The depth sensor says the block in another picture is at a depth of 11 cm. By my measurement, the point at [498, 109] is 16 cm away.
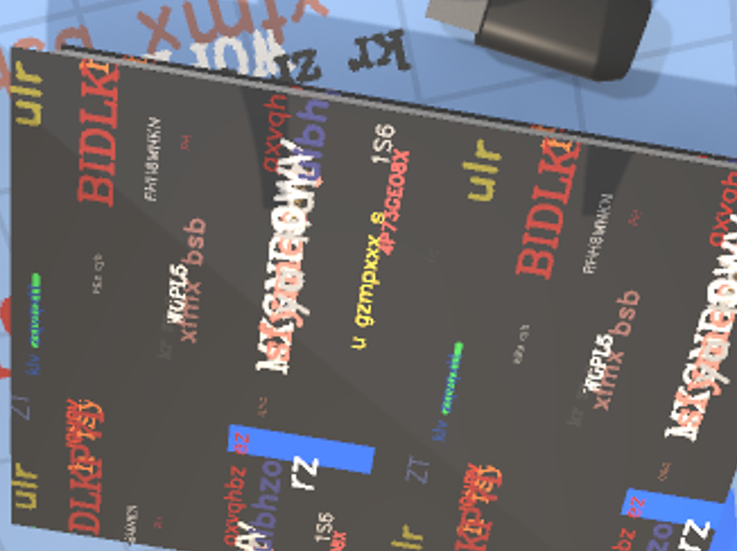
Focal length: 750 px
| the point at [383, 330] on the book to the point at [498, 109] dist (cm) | 5 |
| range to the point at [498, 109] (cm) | 16 |
